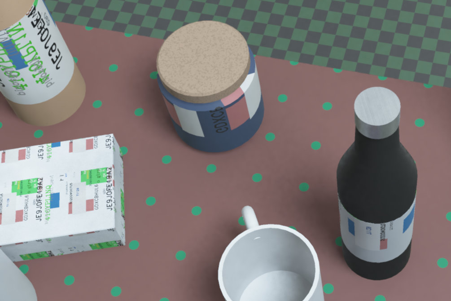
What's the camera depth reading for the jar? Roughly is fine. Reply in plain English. Seen from the camera, the jar lies at a depth of 29 inches.
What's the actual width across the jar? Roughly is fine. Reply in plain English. The width of the jar is 3 inches.
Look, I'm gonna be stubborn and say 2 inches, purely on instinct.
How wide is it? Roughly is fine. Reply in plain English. The width across the jar works out to 3 inches.
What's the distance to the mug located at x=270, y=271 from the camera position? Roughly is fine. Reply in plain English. Along the camera's viewing axis, the mug located at x=270, y=271 is 29 inches out.
